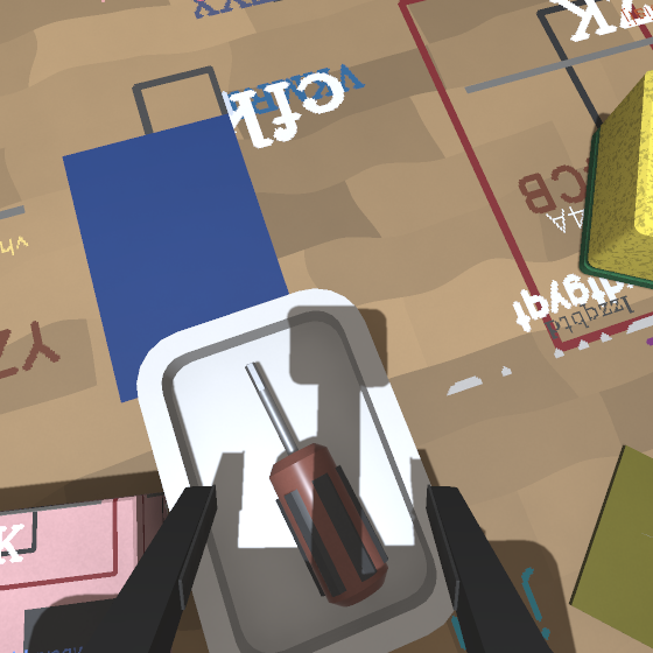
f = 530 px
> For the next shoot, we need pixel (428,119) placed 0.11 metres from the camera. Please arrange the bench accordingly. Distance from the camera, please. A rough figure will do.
Estimated at 0.22 metres.
